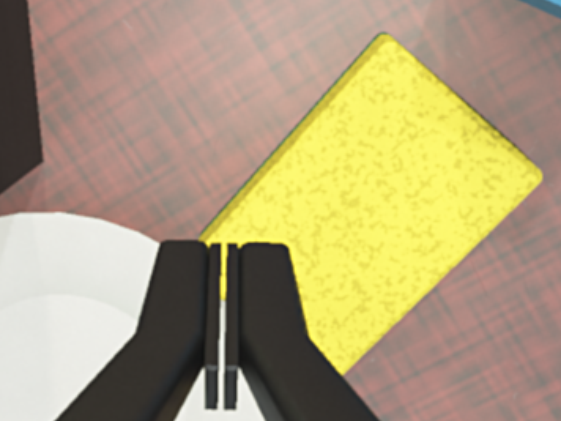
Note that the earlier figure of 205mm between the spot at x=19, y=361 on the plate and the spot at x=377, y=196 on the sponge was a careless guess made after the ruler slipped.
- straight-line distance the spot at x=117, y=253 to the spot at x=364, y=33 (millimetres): 112
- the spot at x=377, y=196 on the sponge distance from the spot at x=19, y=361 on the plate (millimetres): 153
